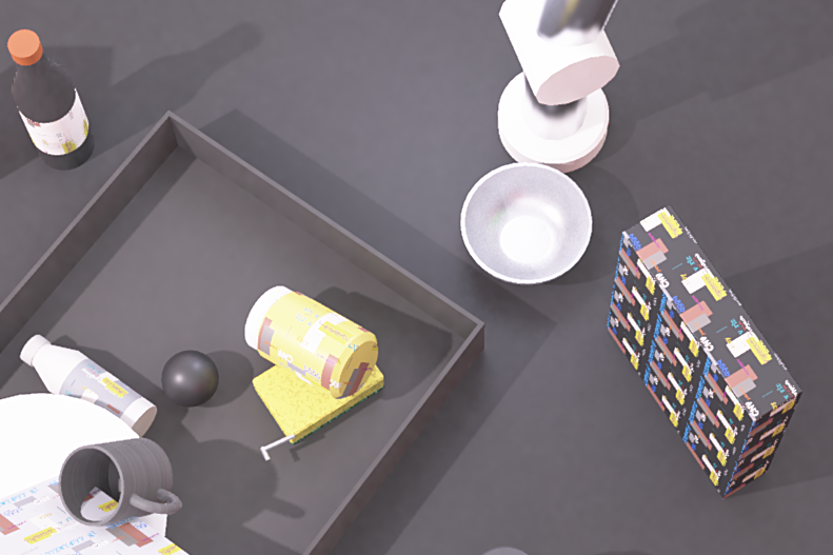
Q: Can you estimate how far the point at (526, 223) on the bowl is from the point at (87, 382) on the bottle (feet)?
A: 1.6 ft
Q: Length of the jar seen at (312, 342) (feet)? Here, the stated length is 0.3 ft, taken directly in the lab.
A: 0.3 ft
